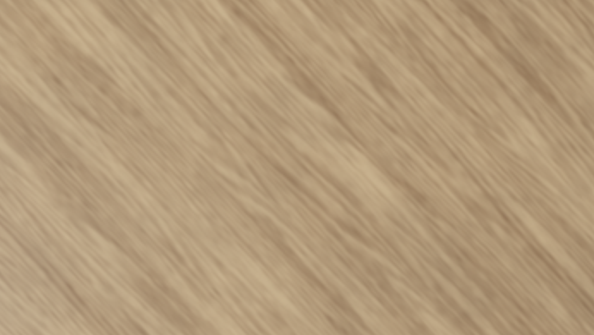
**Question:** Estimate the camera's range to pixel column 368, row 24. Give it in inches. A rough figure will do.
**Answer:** 14 in.

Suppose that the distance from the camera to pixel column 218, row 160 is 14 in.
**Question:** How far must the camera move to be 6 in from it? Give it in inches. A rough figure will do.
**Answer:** 8 in.

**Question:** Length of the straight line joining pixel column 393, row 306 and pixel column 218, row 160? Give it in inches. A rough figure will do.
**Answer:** 5 in.

